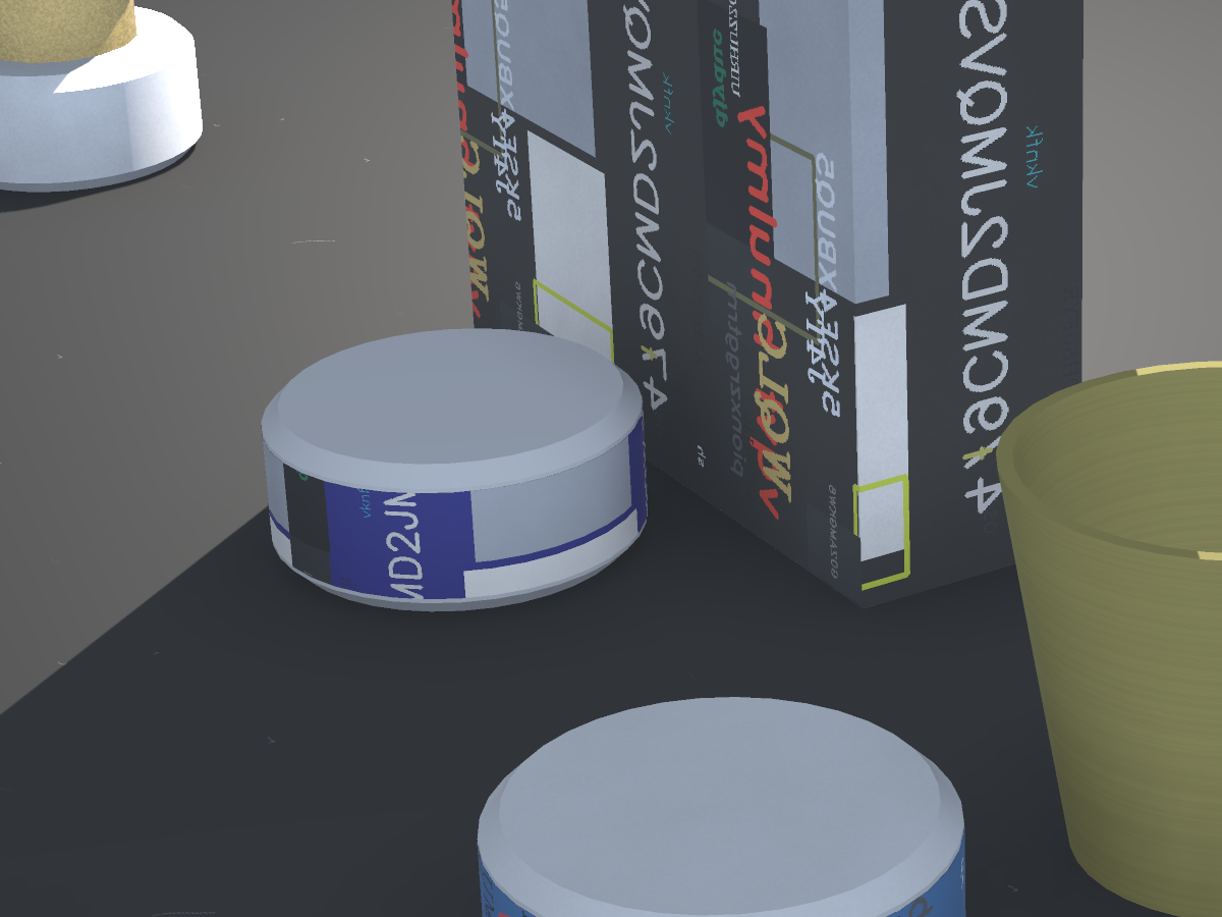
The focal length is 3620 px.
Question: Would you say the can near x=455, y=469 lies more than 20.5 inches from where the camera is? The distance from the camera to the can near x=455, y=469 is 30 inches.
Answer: yep

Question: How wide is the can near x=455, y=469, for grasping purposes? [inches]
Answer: 3.2

